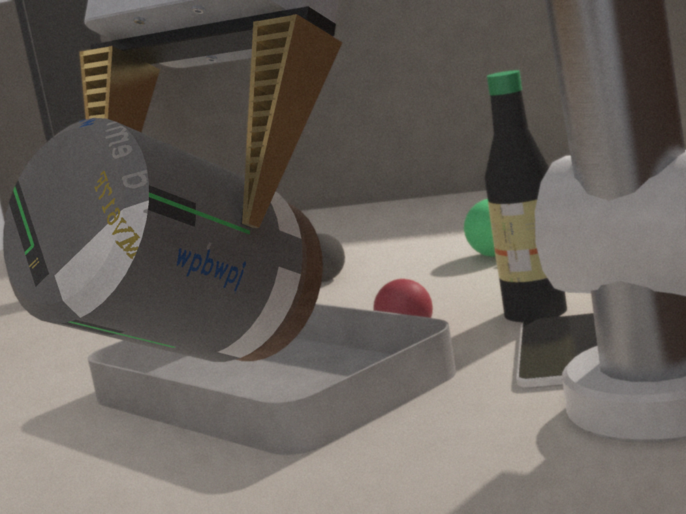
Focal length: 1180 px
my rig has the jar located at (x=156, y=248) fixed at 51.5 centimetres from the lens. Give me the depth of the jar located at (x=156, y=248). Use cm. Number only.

51.5

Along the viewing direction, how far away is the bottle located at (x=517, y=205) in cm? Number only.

133.7

